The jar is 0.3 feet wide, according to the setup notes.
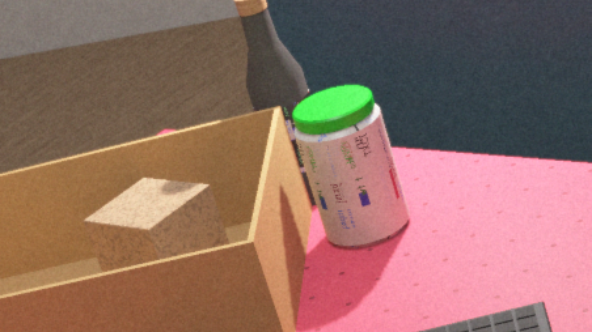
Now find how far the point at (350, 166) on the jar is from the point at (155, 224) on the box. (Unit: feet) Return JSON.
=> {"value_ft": 0.7}
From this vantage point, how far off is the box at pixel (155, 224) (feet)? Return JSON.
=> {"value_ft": 6}
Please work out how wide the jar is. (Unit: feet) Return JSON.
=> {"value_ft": 0.3}
